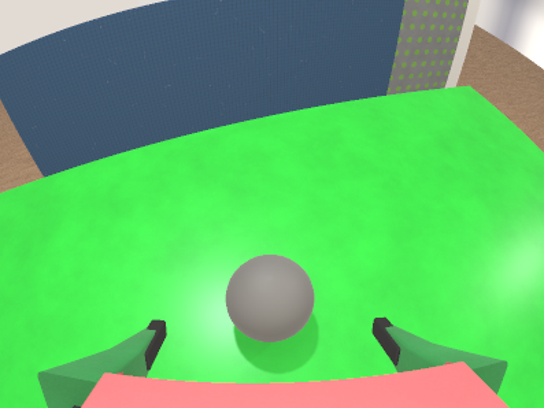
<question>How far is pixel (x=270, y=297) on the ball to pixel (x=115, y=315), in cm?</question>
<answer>15</answer>
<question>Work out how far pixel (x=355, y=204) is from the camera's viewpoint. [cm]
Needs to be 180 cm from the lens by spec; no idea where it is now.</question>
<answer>35</answer>
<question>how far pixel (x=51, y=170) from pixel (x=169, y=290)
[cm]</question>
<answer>55.1</answer>
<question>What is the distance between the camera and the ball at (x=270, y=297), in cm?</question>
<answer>21.3</answer>
